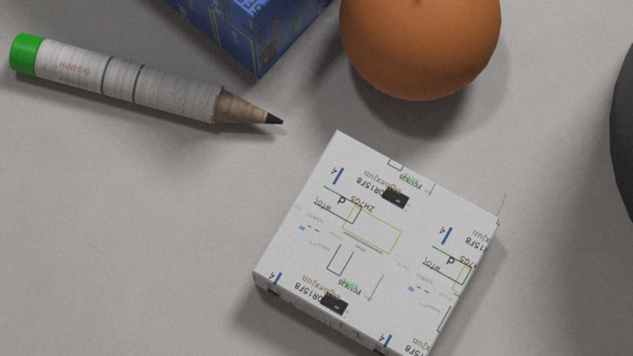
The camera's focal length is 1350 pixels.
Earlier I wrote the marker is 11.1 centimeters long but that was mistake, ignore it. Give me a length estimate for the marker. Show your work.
Distance: about 64.0 cm
Opposite edges: (10, 49), (283, 122)
Apparent size = sqrt((283 - 10)^2 + (122 - 49)^2) = 283 px
Physical size = distance * apparent size / focal length = 64.0 * 283 / 1350 = 13.4 cm
